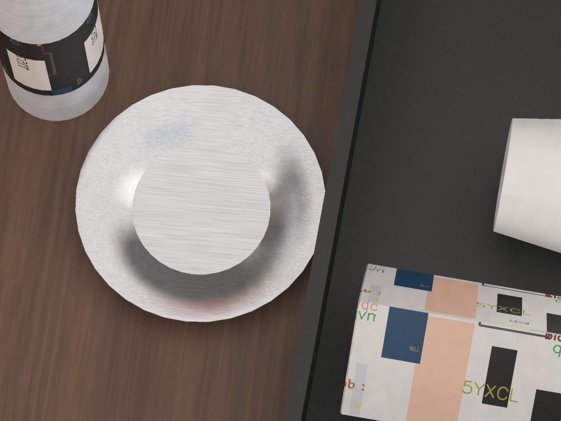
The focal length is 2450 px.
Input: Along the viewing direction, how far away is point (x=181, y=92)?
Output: Close to 1.41m.
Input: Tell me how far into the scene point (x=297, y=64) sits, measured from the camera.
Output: I'd estimate 1.44m.
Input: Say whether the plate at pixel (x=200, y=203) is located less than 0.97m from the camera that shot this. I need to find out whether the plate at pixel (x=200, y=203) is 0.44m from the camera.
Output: no
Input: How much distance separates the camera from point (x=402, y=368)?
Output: 1.3m.
